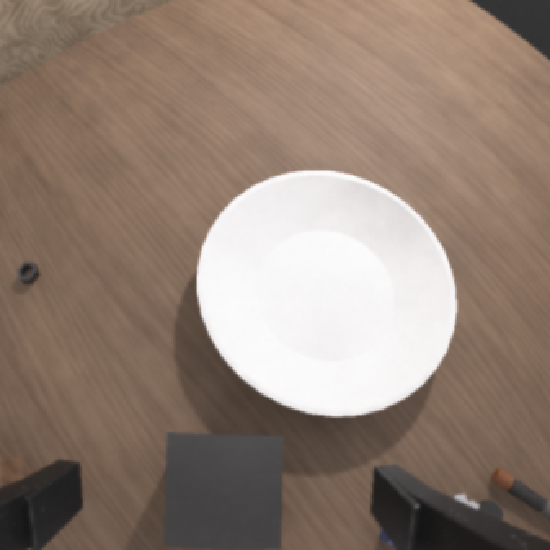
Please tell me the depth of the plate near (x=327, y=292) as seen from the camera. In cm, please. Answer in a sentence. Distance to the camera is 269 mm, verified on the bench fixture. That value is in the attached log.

In camera coordinates, the plate near (x=327, y=292) has a depth of 26.9 centimeters.

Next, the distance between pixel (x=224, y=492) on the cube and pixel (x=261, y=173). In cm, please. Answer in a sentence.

The vector from pixel (x=224, y=492) on the cube to pixel (x=261, y=173) has a length of 21.7 centimeters.

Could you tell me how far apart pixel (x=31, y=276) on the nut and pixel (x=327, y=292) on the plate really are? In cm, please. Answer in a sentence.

Going straight from pixel (x=31, y=276) on the nut to pixel (x=327, y=292) on the plate covers 19.1 centimeters.

